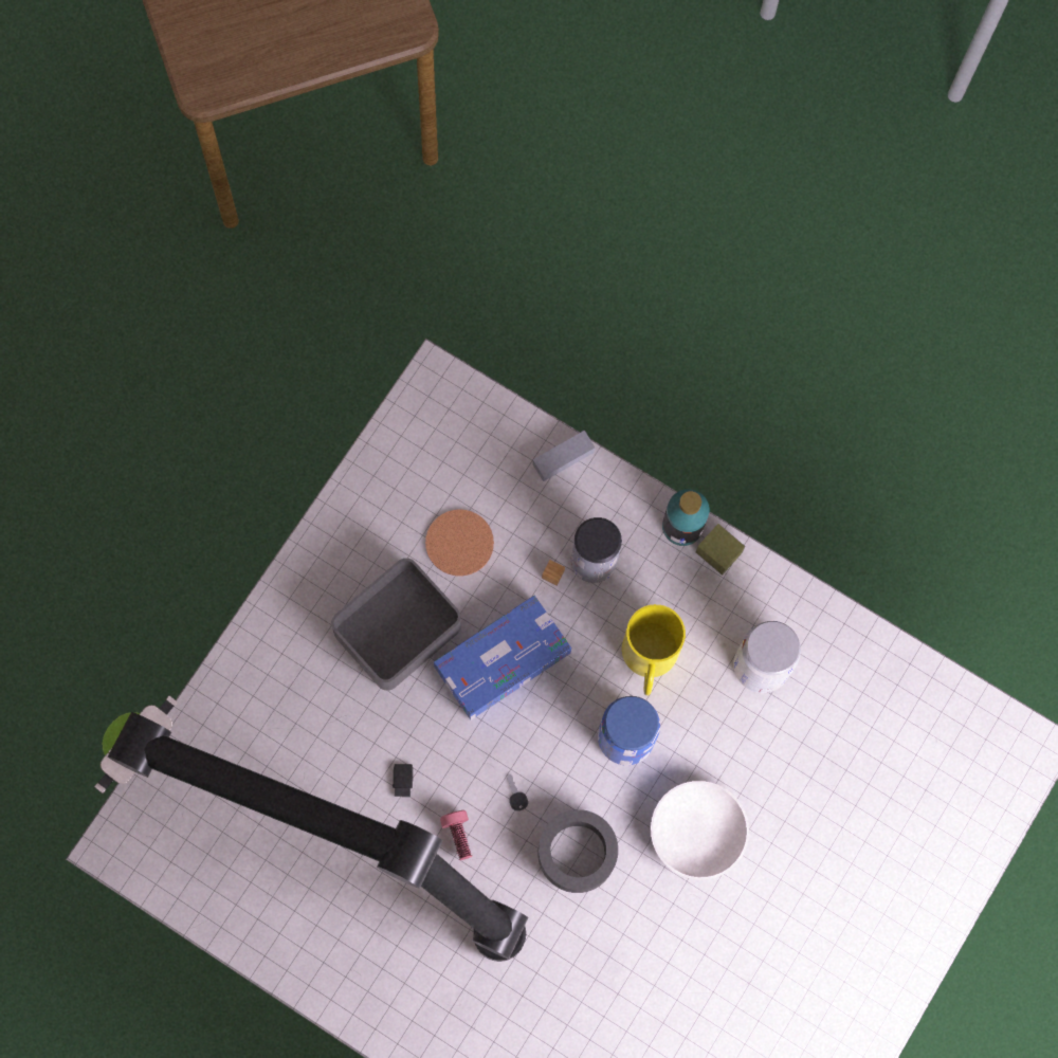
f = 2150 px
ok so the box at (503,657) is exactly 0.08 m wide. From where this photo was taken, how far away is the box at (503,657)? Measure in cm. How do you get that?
Physical span ≈ 8.0 cm (given)
Endpoints: (483, 628), (521, 684)
Span in the image = √((521 - 483)² + (684 - 628)²) = 68 px
Distance from the camera = focal length · physical span / span in the image = 2150 · 8.0 / 68 = 252.9 cm
